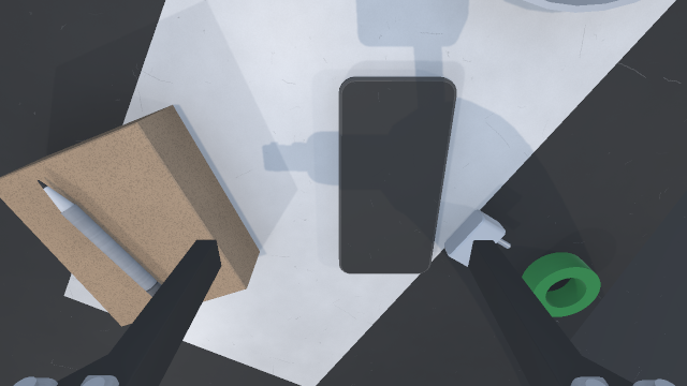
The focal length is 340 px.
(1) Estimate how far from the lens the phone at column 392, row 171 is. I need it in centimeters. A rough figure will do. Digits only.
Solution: 23
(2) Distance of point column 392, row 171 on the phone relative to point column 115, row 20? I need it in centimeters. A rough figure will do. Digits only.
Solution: 19
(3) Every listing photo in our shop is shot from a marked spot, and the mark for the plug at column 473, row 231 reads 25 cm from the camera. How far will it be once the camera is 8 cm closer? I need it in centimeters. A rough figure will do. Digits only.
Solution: 17
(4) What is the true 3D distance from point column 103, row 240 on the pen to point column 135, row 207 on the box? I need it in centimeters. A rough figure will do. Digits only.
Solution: 3
